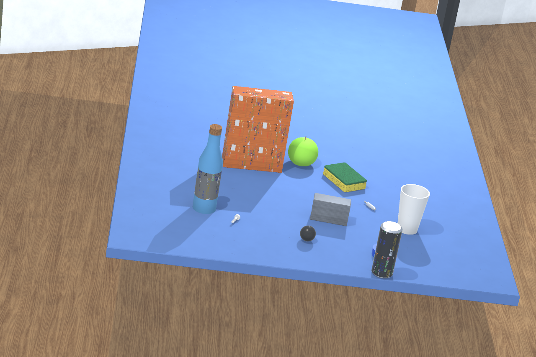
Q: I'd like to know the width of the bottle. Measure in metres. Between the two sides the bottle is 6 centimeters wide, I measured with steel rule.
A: 0.06 meters.
